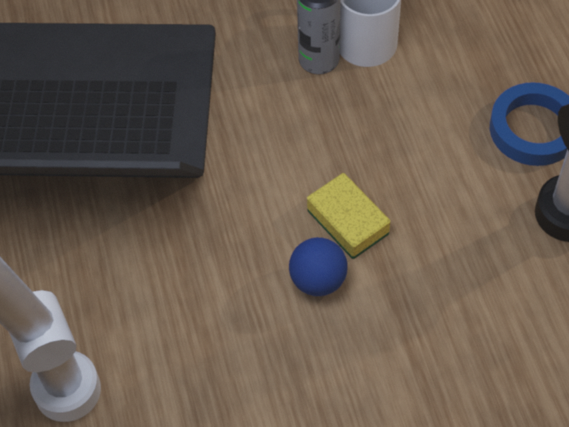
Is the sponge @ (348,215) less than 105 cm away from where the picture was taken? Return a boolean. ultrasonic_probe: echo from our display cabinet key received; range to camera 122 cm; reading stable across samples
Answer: false
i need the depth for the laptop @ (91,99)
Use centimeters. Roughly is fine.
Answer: 147
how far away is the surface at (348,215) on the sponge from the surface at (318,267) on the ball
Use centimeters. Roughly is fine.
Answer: 10
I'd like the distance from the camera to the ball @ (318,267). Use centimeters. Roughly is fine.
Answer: 127
